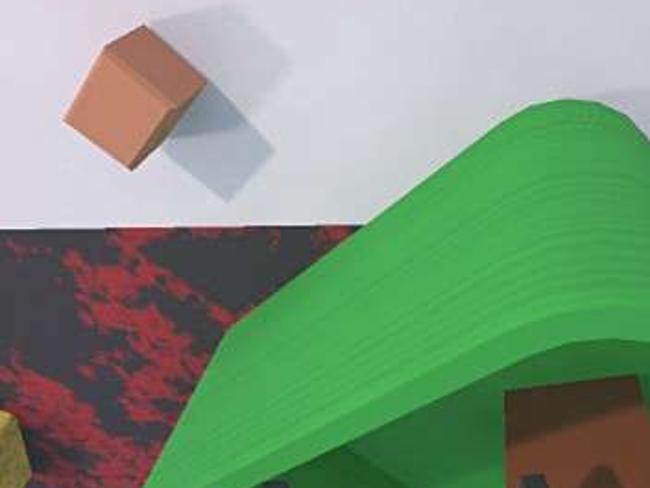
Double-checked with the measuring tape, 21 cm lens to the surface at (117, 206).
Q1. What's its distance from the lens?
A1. 21 cm

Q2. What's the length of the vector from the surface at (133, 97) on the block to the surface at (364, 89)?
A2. approximately 6.1 cm

